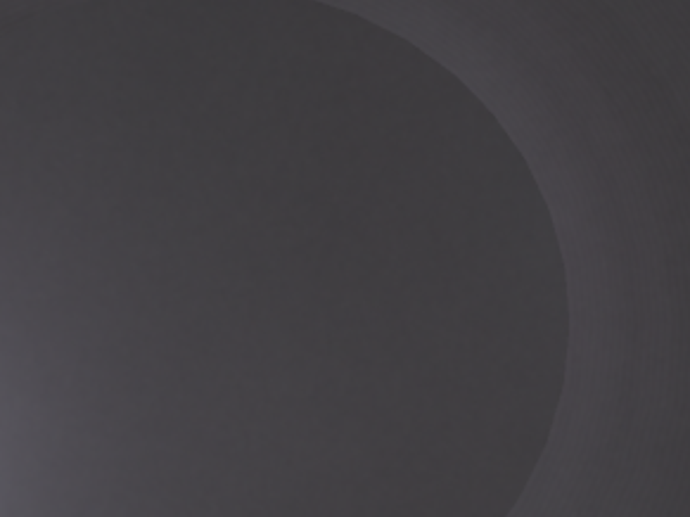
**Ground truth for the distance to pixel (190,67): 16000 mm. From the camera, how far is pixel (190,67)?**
16000 mm can't be right. It looks like about 239 mm.

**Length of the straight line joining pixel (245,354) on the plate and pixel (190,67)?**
65 mm

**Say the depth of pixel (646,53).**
231 mm

